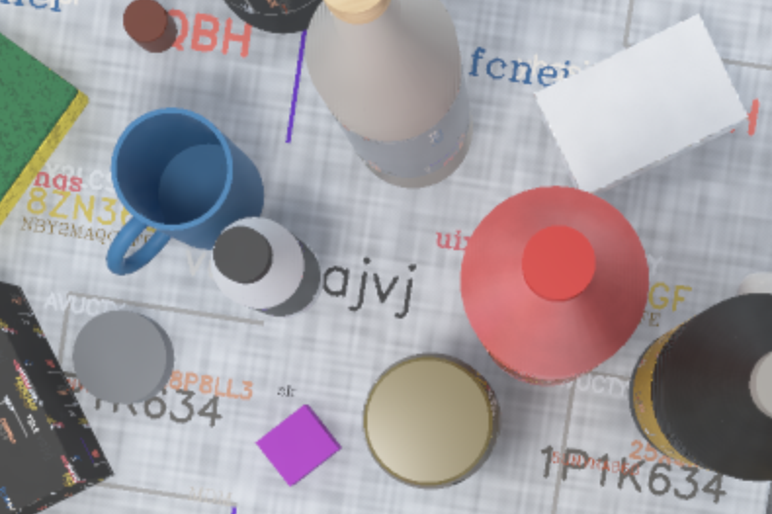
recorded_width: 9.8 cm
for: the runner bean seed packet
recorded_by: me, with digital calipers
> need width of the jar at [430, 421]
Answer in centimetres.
7.5
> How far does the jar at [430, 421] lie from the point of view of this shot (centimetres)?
76.1
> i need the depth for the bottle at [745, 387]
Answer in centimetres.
58.4
